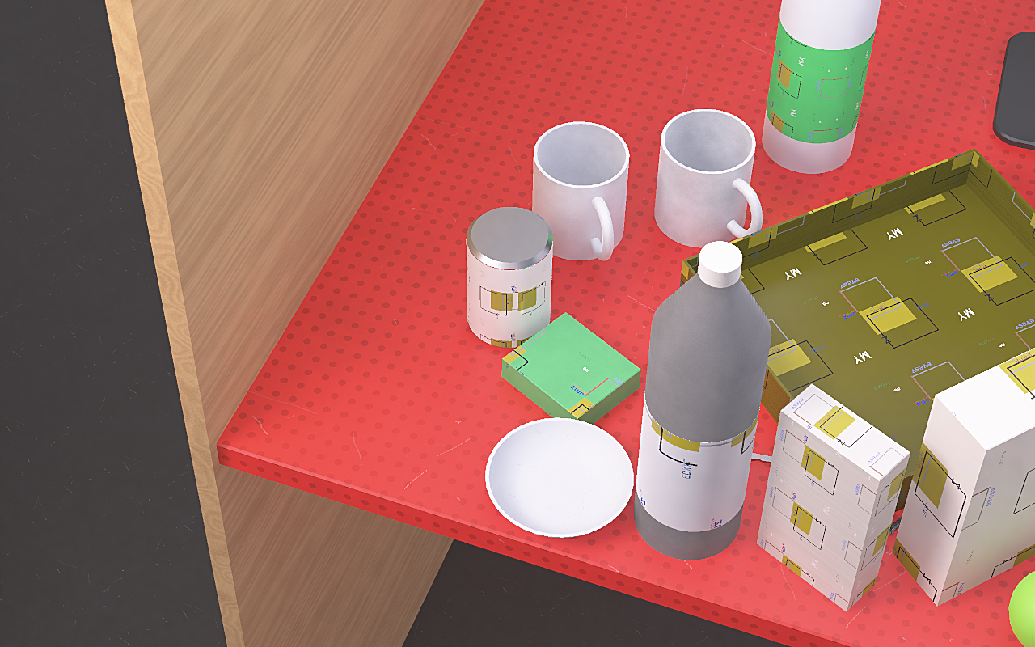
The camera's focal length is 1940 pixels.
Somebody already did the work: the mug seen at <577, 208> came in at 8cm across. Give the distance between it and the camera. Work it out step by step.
Actual size ≈ 8.0 cm (your figure)
Edge pixels: (533, 189), (626, 192)
Size in pixels = √((626 − 533)² + (192 − 189)²) = 93 px
Depth = focal length × actual size ÷ size in pixels = 1940 × 8.0 ÷ 93 = 166.9 cm
